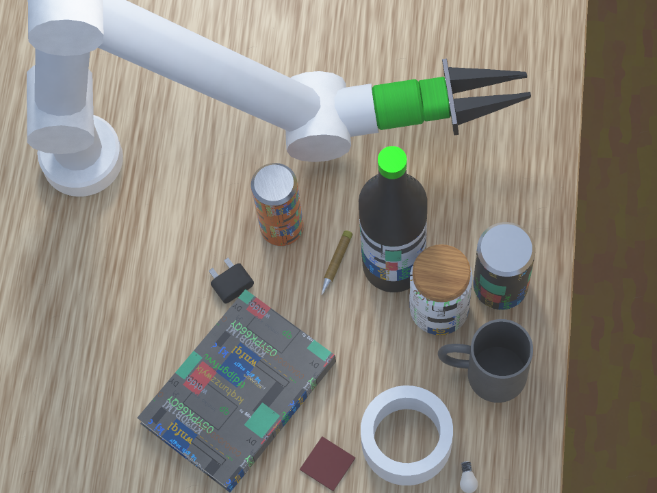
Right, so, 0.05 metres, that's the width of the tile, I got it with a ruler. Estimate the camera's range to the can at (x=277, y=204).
~2.1 metres
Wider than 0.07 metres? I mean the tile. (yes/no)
no
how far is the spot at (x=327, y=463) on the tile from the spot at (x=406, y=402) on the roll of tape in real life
~0.13 metres
